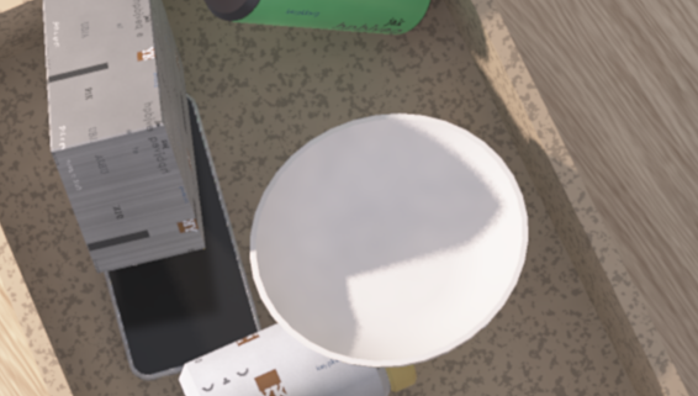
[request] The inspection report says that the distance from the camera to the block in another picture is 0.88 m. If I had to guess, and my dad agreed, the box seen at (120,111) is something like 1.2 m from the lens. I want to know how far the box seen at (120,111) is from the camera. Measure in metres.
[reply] 1.21
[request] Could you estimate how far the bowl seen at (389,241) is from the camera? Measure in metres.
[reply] 1.29
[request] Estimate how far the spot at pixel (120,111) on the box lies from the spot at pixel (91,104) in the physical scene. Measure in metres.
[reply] 0.02
